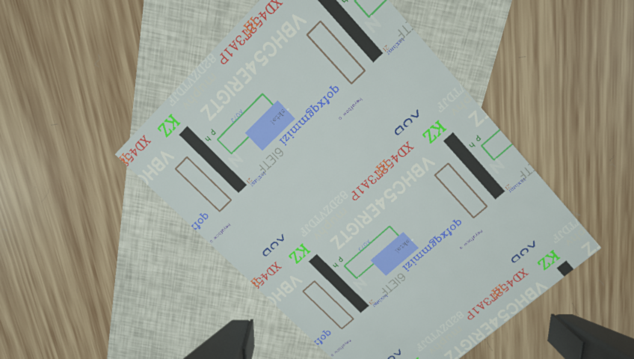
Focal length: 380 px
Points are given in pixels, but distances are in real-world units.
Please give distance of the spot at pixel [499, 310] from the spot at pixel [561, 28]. about 0.208 m
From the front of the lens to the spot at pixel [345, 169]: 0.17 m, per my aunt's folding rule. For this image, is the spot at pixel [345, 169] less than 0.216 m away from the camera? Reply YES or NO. YES
